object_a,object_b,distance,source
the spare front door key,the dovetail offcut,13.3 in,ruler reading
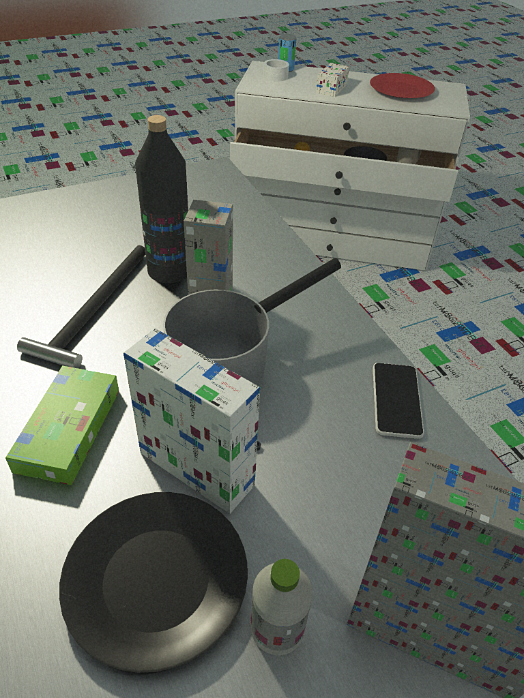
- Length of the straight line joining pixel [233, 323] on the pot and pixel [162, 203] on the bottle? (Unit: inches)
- Approximately 9.7 in.
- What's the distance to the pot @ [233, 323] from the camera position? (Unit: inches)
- Approximately 42.2 in.
